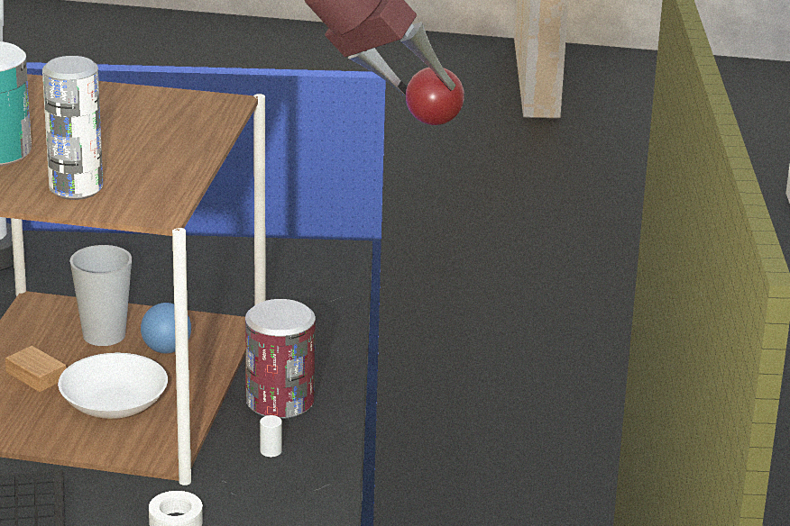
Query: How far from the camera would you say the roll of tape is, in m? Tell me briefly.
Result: The camera is 1.95m from the roll of tape.
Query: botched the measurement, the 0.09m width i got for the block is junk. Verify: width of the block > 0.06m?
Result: nope
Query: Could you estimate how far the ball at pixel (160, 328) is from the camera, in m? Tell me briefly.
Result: Roughly 2.17m.
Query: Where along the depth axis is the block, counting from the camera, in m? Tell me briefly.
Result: The camera is 2.14m from the block.
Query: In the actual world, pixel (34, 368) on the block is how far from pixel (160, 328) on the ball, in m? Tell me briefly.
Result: About 0.14m apart.
